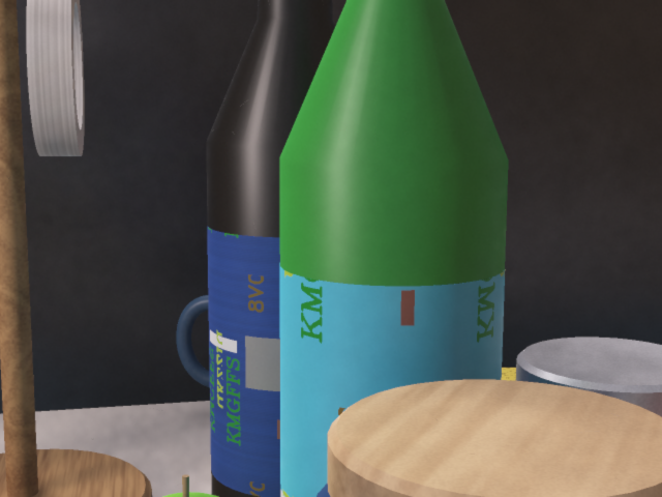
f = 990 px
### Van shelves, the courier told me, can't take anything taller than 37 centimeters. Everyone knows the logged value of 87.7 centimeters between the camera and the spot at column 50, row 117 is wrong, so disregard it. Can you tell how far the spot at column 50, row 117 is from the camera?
55.7 centimeters

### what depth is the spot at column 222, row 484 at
42.8 centimeters

